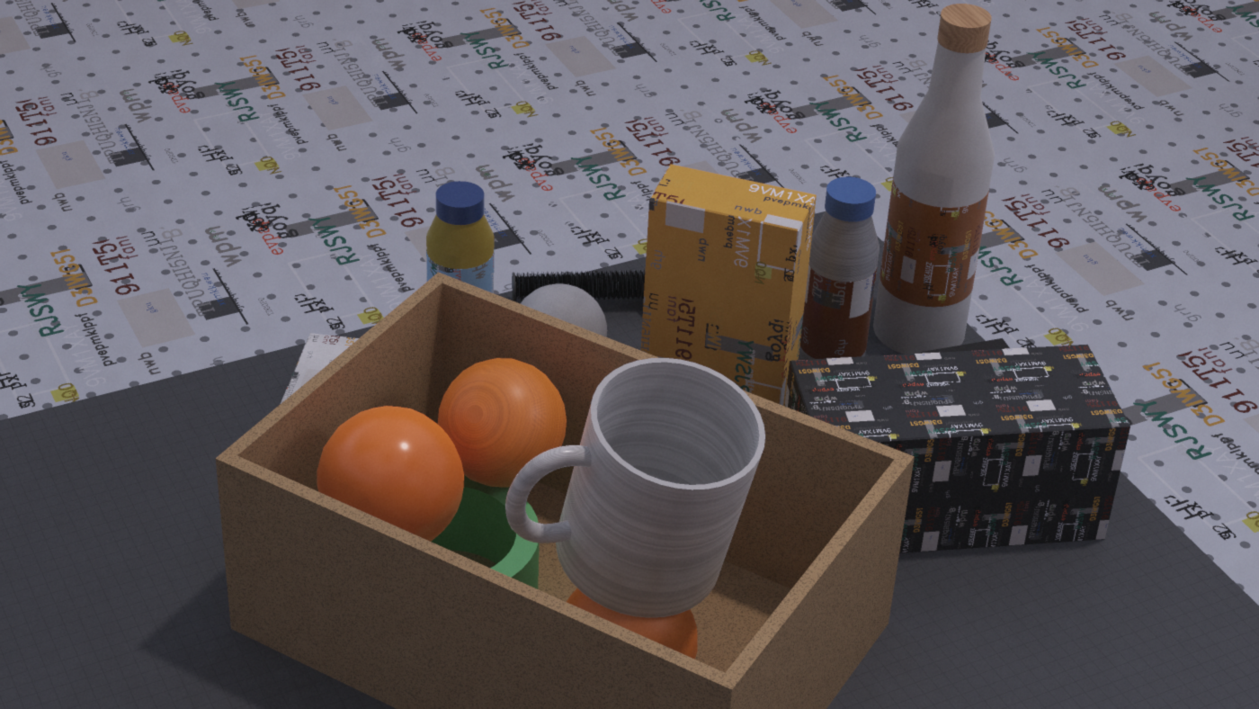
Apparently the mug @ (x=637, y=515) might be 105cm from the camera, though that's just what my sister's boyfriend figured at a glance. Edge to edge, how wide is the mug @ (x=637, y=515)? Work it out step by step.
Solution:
Distance from the camera: about 110.5 cm
Opposite edges: (571, 580), (742, 390)
Size in the image = sqrt((742 - 571)^2 + (580 - 390)^2) = 256 px
Focal length: about 2210 px
Physical size = distance from the camera * size in the image / focal length = 110.5 * 256 / 2210 = 12.8 cm
